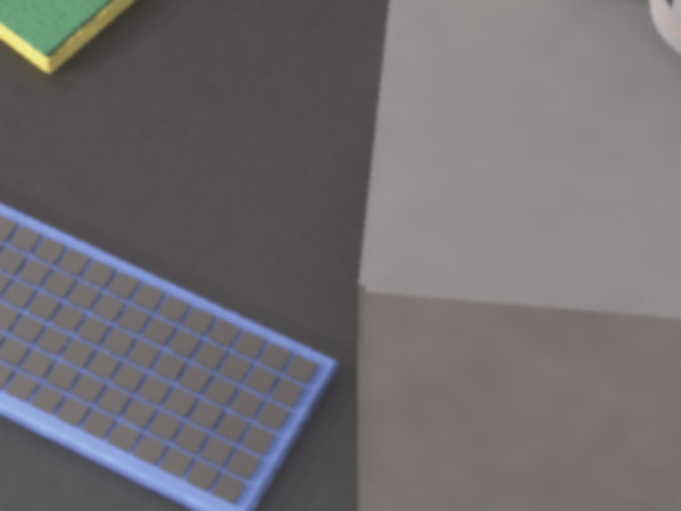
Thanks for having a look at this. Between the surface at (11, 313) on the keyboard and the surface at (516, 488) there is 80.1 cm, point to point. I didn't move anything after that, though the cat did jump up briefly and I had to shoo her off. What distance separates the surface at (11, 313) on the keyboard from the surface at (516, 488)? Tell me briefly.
80.1 cm, going by the figure you gave.
